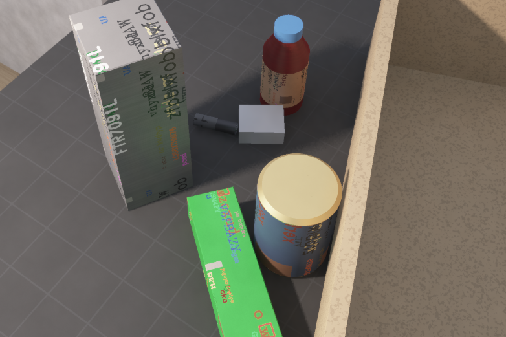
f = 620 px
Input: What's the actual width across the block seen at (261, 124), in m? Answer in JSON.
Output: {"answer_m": 0.05}
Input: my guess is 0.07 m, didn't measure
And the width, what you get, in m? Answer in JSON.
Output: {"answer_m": 0.05}
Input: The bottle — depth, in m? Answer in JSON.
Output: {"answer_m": 0.67}
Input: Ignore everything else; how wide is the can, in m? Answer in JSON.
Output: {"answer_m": 0.07}
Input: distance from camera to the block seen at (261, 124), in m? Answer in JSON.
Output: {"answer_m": 0.7}
